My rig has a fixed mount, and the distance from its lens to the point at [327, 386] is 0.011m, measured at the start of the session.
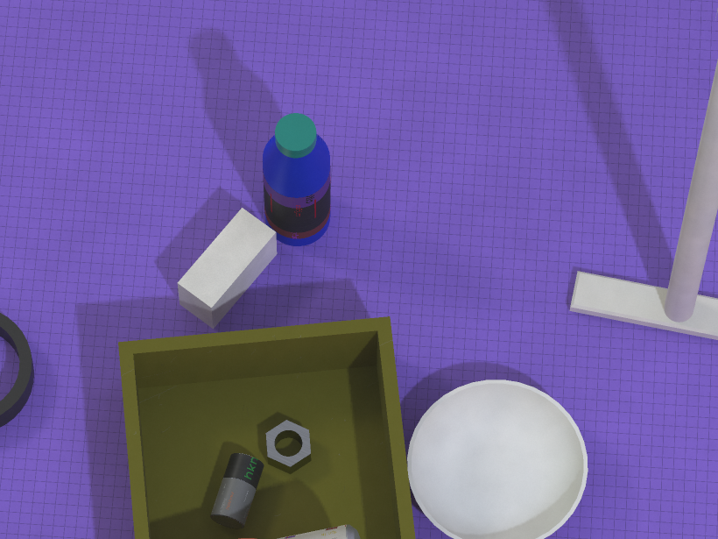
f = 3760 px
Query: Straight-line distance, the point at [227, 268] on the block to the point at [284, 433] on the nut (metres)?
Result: Estimated: 0.13m.
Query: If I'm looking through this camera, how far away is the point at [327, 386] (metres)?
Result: About 2.81m, going by the photo. Is 0.011m a typo?
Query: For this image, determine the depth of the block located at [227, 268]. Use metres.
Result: The camera is 2.81m from the block located at [227, 268].
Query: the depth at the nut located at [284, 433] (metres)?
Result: Maybe 2.79m.
